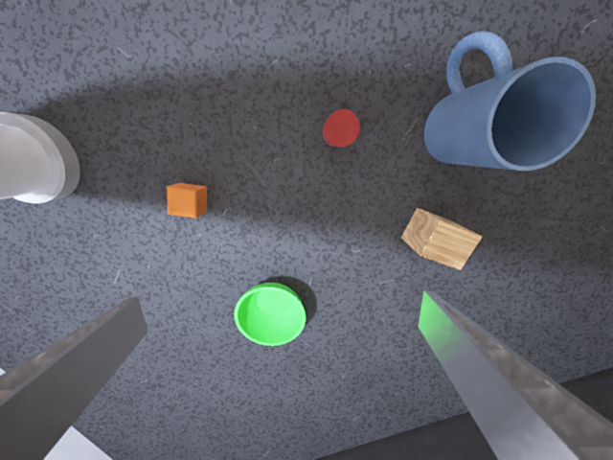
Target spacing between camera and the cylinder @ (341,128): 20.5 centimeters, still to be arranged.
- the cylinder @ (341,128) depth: 21.1 centimeters
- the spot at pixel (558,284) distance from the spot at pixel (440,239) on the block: 22.2 centimeters
